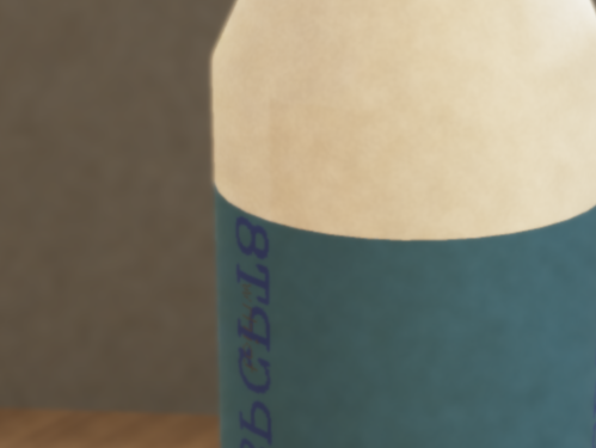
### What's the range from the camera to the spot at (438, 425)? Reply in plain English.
About 312 mm from the camera.

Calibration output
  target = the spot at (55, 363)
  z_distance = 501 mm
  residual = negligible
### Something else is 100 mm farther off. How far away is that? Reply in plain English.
It works out to 601 mm.

